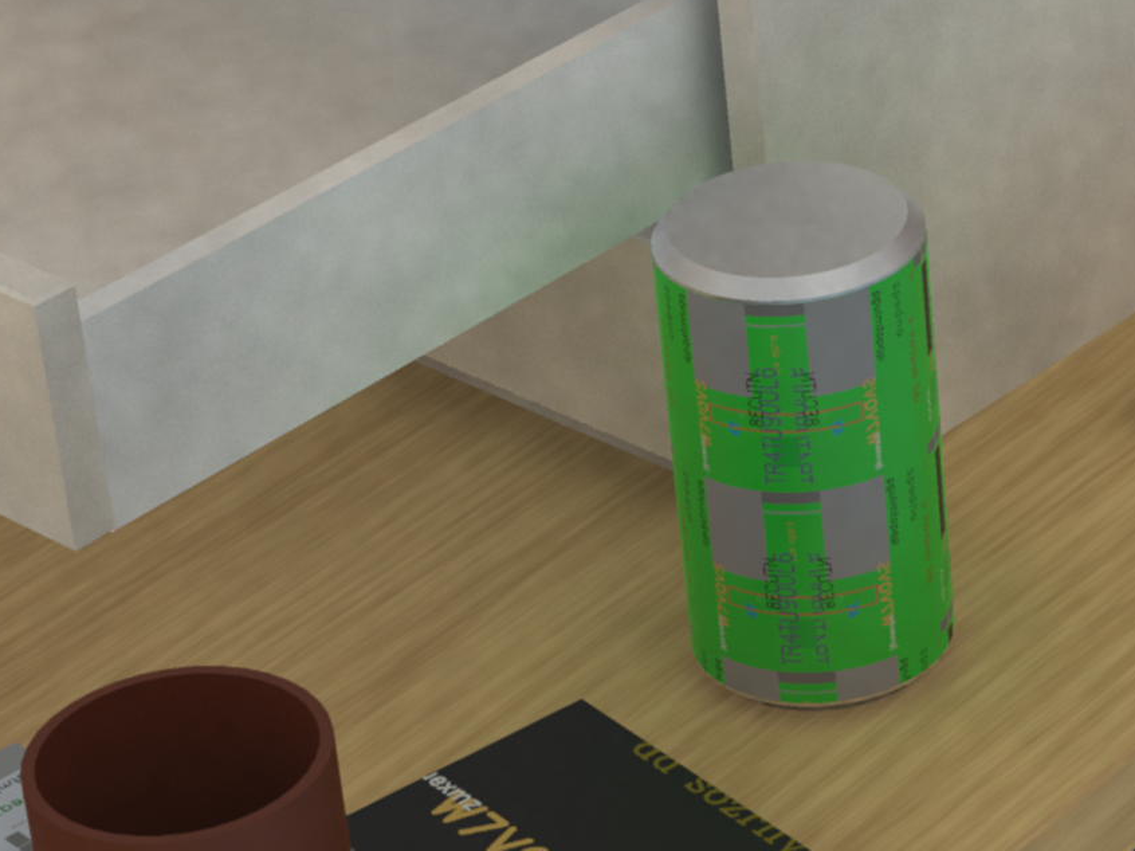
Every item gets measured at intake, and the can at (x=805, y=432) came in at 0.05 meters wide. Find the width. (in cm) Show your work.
Real span: about 5.0 cm (as stated)
There's nothing to calculate: the width is 5.0 cm.
